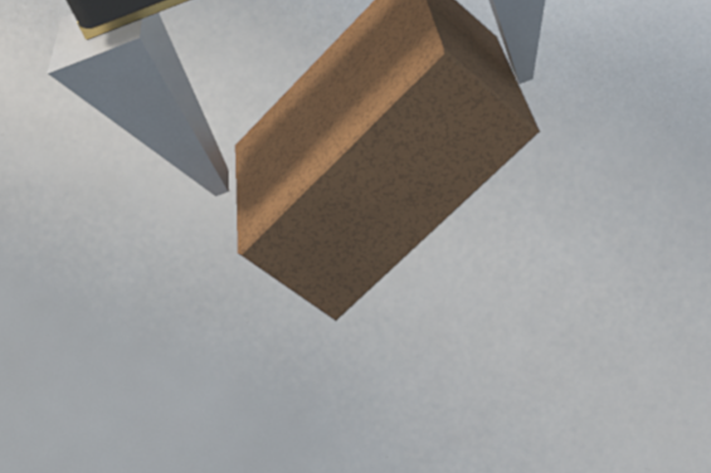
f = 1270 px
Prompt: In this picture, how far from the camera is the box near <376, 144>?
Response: Depth: 32.1 centimeters.

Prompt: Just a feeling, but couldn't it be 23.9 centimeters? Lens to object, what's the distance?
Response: It's 32.1 centimeters away.

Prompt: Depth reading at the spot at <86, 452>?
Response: Its depth is about 48.8 centimeters.

